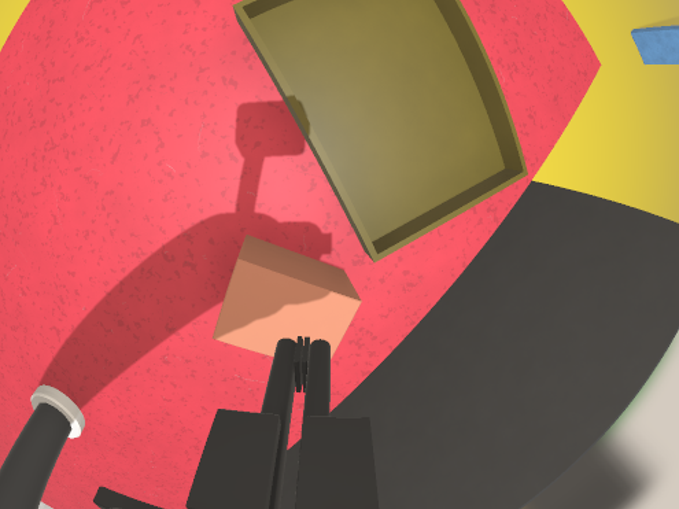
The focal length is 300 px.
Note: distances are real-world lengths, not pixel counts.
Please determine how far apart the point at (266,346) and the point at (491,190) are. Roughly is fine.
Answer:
23 cm
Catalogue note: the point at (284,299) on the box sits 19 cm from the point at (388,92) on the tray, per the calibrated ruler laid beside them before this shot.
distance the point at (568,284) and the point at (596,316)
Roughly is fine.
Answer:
10 cm
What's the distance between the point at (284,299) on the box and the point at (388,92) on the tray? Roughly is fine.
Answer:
19 cm
